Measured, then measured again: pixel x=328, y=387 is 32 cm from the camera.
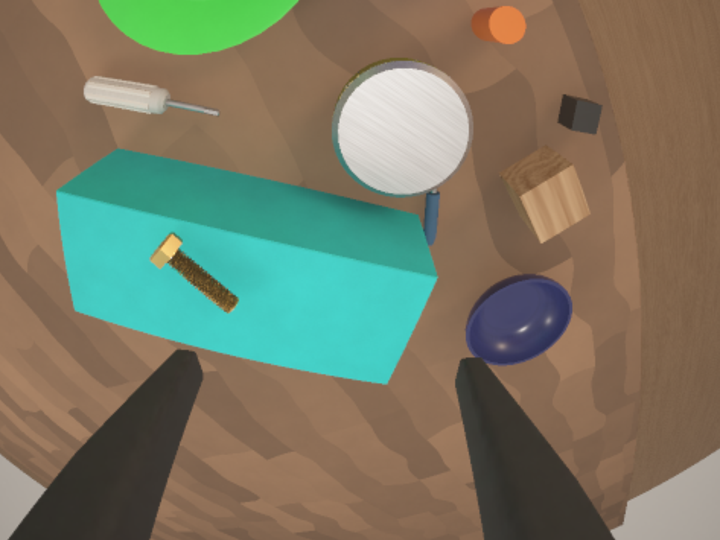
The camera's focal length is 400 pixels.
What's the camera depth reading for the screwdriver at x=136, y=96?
17.4 cm
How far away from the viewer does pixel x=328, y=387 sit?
32 cm
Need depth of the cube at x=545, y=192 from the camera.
18.9 cm
